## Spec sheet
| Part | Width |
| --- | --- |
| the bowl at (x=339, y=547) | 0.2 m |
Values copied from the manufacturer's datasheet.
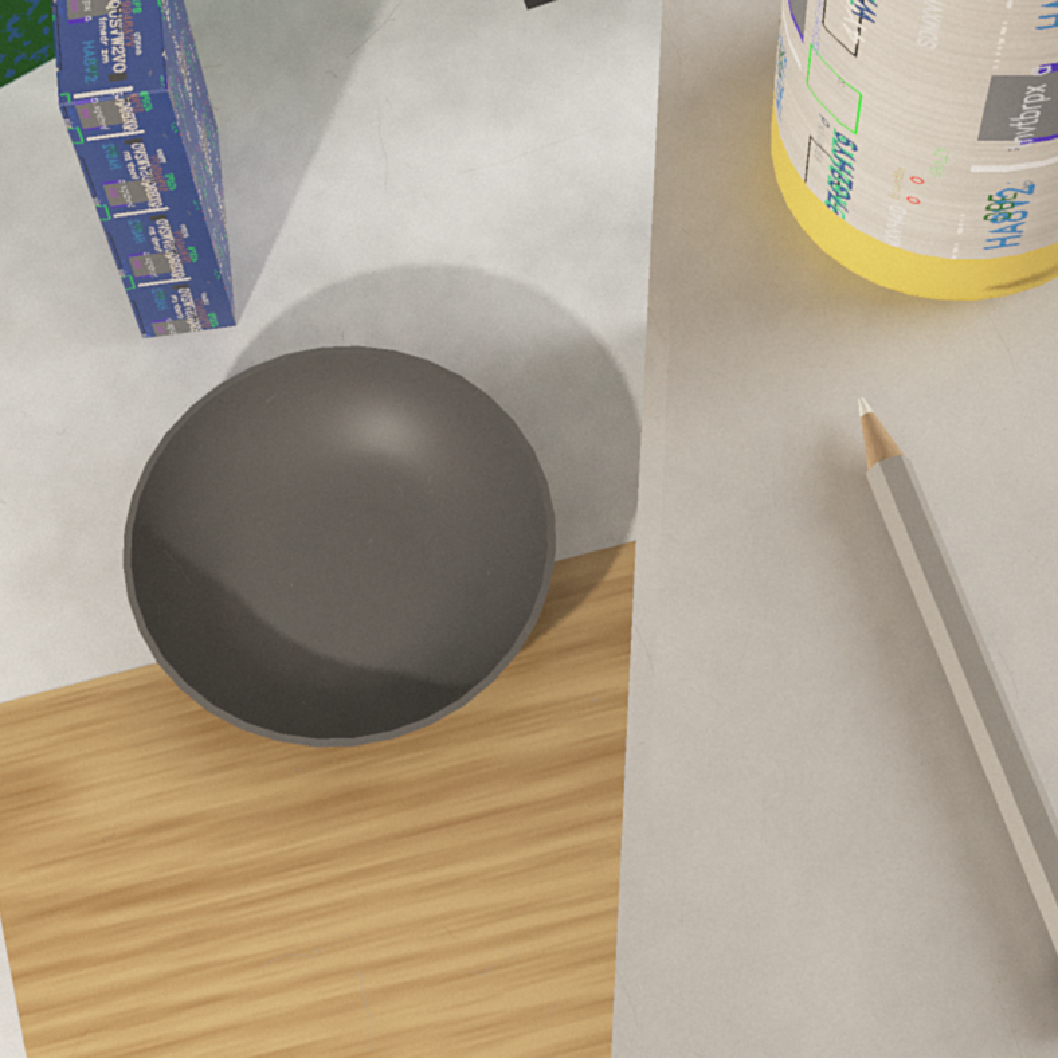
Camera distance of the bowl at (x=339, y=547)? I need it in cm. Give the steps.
Actual span ≈ 20.0 cm (from the question)
Edges: (124, 546), (555, 546)
Apparent span = 555 - 124 = 431 px
Focal length ≈ 2730 px
Depth = focal length * actual span / apparent span = 2730 * 20.0 / 431 = 126.7 cm
